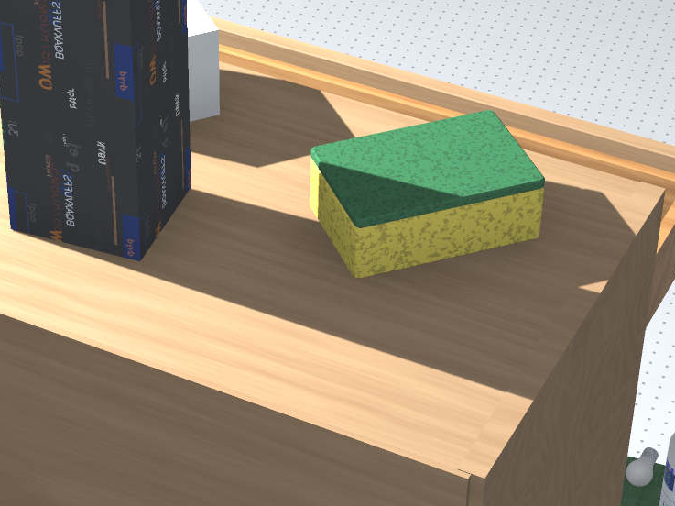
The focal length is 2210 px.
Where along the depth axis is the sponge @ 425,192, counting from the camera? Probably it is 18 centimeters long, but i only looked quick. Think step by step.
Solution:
Actual span ≈ 11.9 cm
Opposite edges: (316, 216), (536, 168)
Span in pixels = sqrt((536 - 316)^2 + (216 - 168)^2) = 225 px
Distance = focal length * actual span / span in pixels = 2210 * 11.9 / 225 = 116.9 cm
